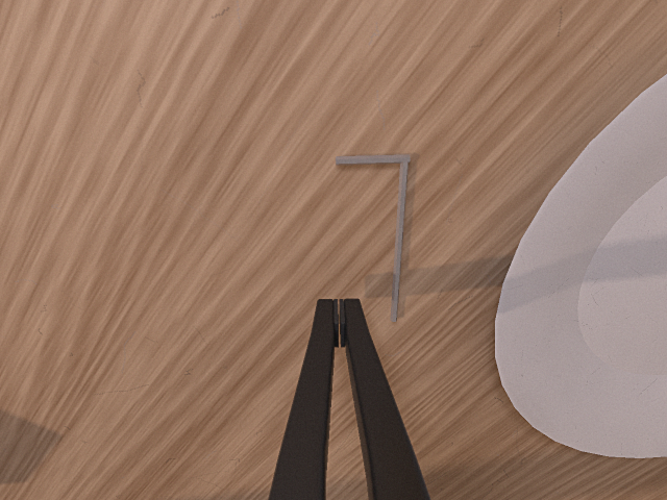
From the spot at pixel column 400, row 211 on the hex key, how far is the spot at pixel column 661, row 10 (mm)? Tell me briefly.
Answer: ~119 millimetres
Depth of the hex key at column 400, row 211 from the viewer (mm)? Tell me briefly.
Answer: Roughly 151 millimetres from the viewpoint.
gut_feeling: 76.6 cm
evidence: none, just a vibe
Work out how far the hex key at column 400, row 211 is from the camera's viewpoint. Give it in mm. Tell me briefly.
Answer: Estimated at 151 millimetres.
